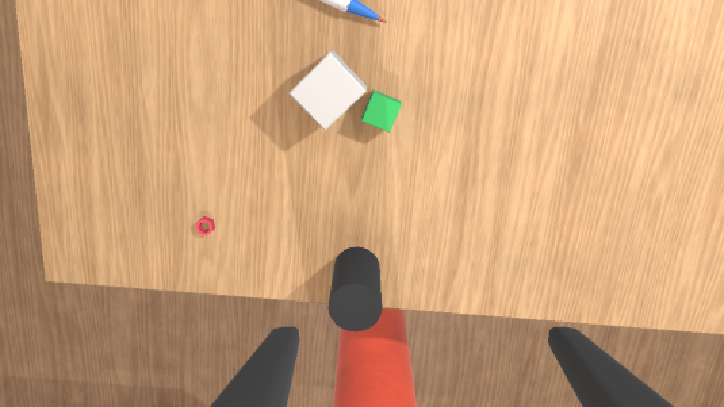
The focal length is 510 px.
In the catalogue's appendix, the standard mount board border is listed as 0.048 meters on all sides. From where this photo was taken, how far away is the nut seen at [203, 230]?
0.414 meters
